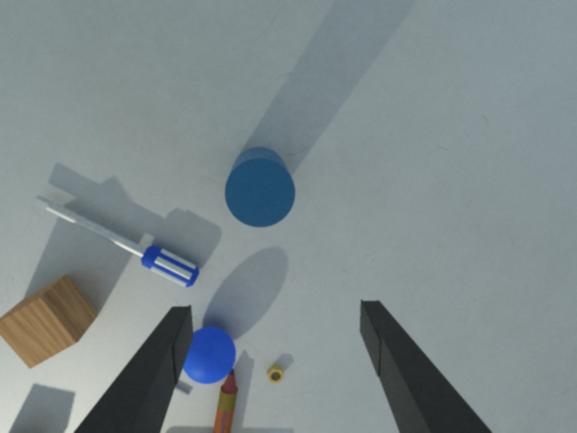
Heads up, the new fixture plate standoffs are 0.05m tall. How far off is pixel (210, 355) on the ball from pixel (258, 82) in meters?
Close to 0.2m.
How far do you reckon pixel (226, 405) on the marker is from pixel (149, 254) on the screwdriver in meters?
My estimate is 0.14m.
